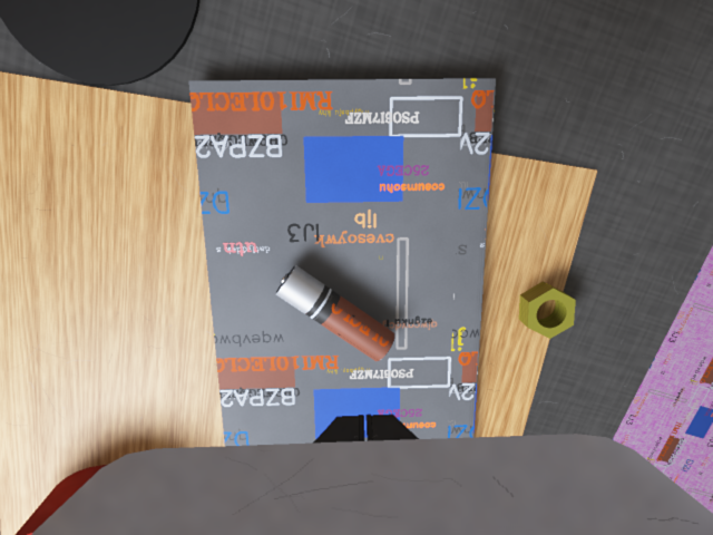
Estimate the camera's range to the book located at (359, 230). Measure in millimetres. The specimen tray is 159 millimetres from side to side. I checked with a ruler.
~240 millimetres
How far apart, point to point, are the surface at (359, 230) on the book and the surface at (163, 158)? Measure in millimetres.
~108 millimetres
